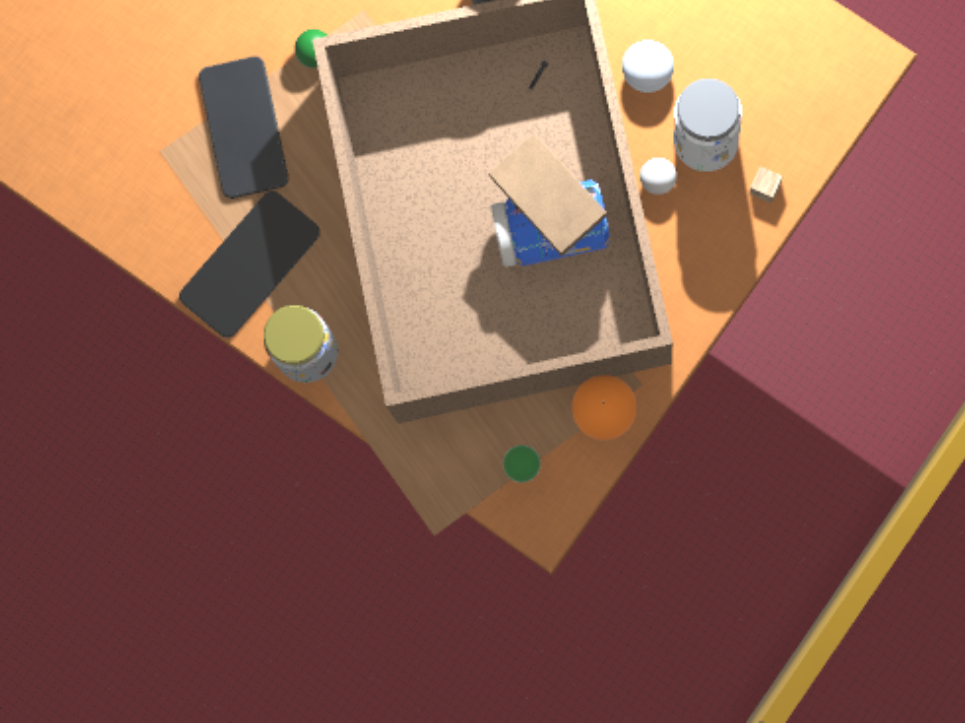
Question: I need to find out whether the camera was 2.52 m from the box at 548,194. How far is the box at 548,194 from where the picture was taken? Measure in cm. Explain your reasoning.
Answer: Physical size ≈ 6.4 cm
Opposite edges: (524, 215), (569, 174)
Apparent size = √((569 - 524)² + (215 - 174)²) = 61 px
Focal length ≈ 2520 px
Distance from the camera = focal length × physical size / apparent size = 2520 × 6.4 / 61 = 264.4 cm
